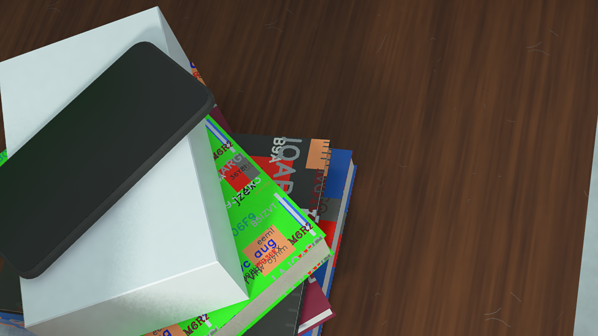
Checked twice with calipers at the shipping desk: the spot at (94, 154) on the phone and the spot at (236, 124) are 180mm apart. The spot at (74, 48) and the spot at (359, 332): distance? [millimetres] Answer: 242mm.
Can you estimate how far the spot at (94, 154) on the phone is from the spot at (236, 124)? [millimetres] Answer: 180mm.
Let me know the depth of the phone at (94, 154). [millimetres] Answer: 424mm.
